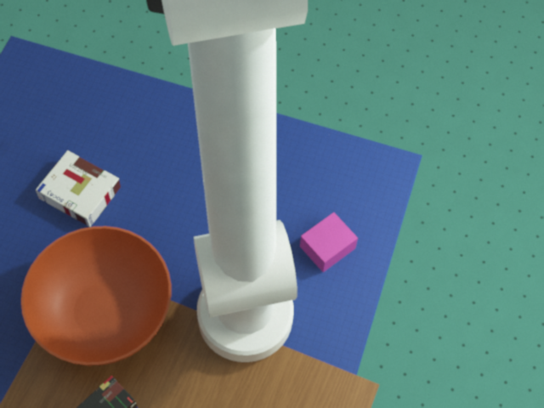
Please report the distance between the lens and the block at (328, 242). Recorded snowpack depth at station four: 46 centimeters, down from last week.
120 centimeters
